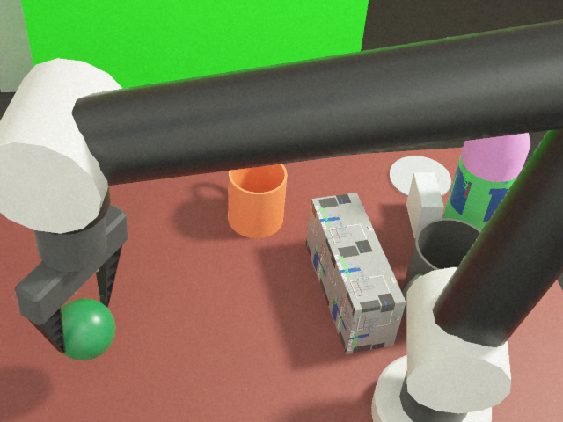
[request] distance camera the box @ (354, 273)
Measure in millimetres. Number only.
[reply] 953
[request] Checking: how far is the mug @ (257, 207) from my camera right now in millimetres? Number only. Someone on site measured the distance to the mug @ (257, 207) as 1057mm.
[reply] 1057
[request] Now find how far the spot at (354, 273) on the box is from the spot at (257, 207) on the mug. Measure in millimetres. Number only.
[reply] 175
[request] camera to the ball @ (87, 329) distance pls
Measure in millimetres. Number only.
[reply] 846
